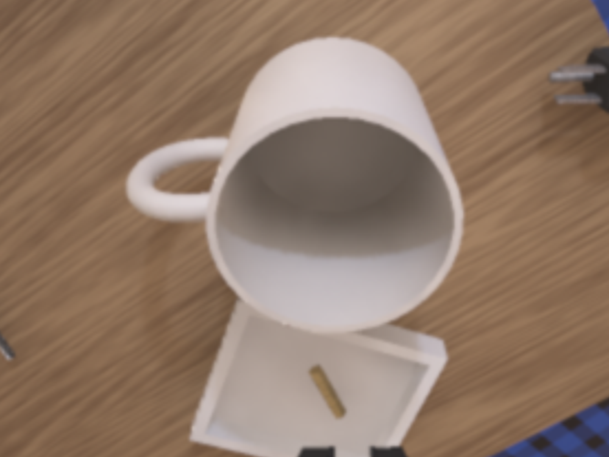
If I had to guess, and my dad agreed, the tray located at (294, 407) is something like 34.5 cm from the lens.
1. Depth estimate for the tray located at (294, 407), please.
38.4 cm
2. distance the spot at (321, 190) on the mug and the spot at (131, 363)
15.2 cm
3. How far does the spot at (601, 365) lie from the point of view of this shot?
36.7 cm
